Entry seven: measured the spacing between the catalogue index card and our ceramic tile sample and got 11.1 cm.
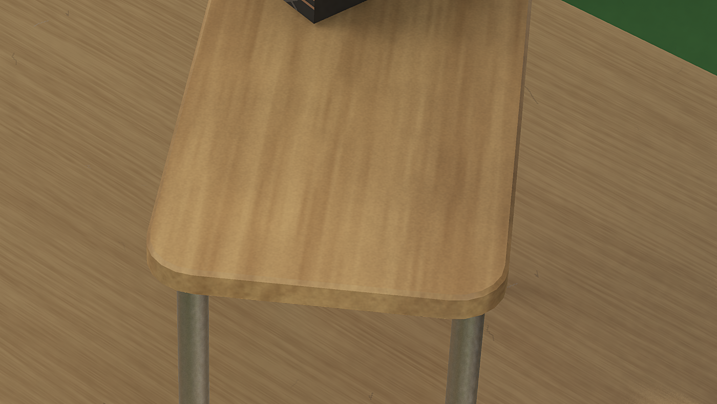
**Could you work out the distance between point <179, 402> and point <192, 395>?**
The vector from point <179, 402> to point <192, 395> has a length of 0.7 cm.

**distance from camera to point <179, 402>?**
The distance between the lens and point <179, 402> is 63.2 cm.

